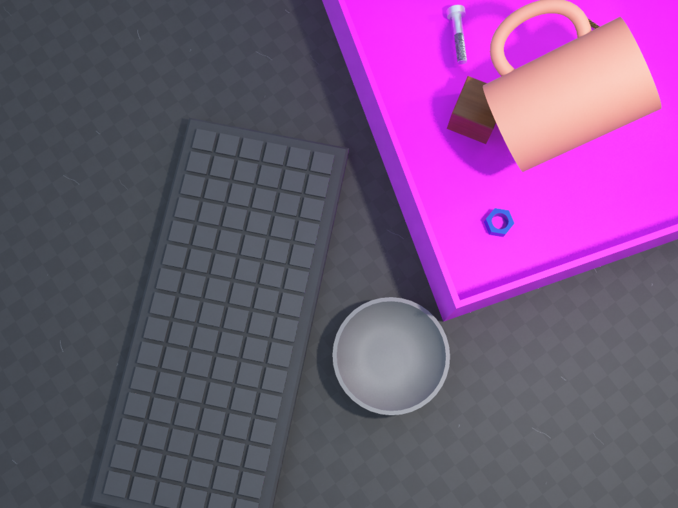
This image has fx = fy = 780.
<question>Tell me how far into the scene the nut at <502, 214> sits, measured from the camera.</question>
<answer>60.3 cm</answer>
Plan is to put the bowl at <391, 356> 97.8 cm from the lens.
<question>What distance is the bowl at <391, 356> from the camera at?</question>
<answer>58.8 cm</answer>
